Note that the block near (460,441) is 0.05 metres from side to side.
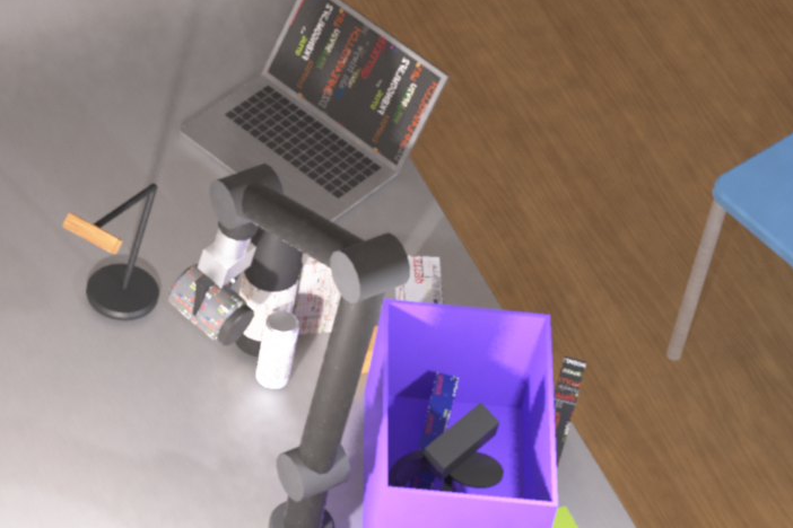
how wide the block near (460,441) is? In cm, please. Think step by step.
Real size = 5.0 cm (given)
So the width is 5.0 cm.
